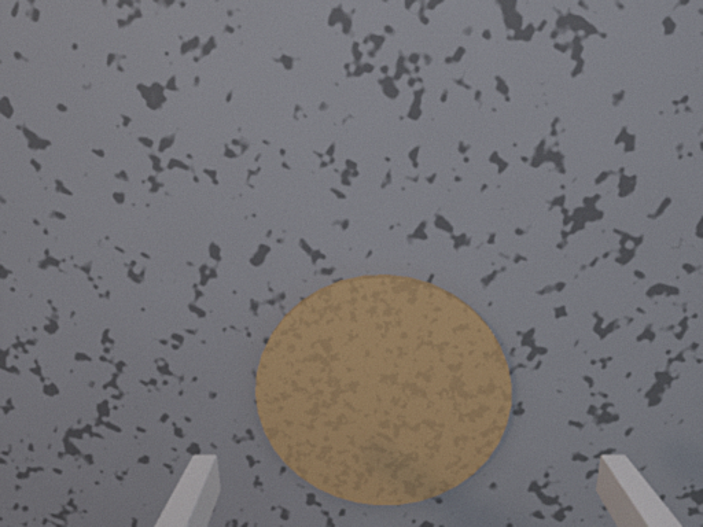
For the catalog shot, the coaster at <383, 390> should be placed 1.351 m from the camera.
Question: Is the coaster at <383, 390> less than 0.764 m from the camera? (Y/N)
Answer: Y

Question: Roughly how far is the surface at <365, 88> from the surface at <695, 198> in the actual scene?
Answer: 0.11 m

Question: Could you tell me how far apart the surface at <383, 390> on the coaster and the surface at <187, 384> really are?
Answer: 0.073 m

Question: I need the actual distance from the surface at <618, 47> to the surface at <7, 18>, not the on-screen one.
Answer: 0.186 m

